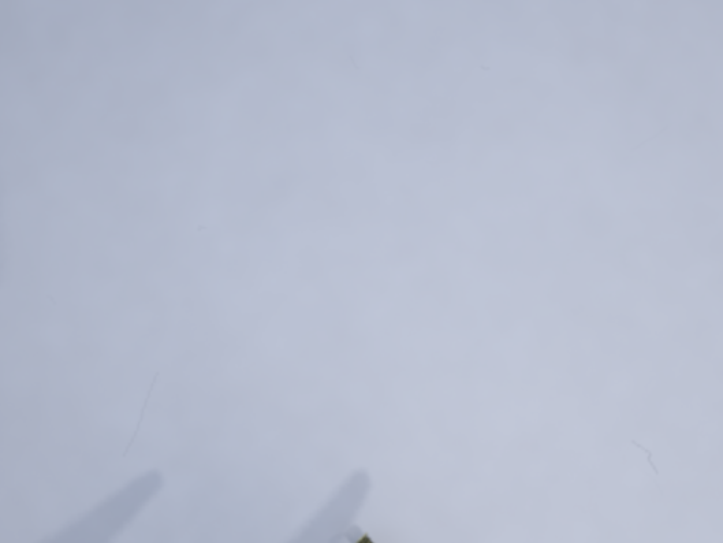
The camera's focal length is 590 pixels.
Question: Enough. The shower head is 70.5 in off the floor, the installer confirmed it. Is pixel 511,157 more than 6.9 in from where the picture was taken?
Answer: yes

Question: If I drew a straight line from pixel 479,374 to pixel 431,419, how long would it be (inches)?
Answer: 1.1 in

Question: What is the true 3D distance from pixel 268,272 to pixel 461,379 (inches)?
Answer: 3.7 in

